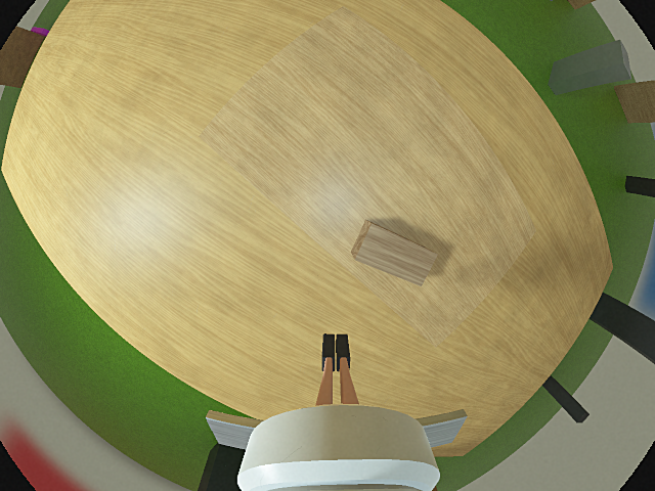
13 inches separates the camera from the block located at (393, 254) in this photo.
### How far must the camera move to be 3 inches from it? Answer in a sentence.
That comes to 10 inches.

